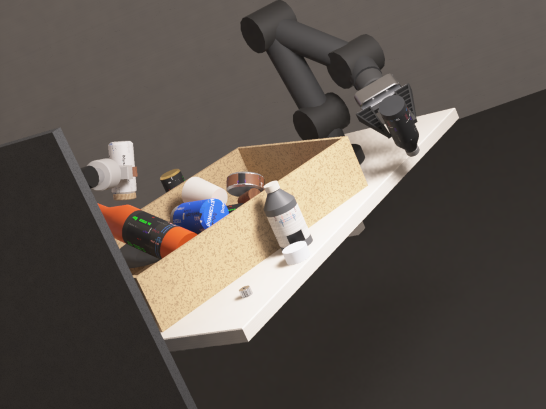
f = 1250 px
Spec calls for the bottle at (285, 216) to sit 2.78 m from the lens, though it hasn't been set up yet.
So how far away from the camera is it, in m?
Approximately 2.47m

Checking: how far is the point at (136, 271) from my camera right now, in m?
Approximately 2.8m

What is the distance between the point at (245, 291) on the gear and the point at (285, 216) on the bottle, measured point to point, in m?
Approximately 0.19m

